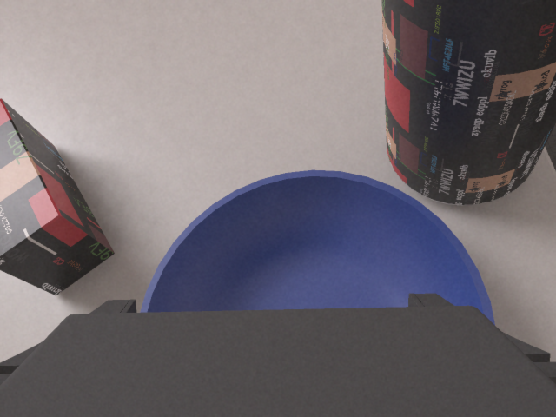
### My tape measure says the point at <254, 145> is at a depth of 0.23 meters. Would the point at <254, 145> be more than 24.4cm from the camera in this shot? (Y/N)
N

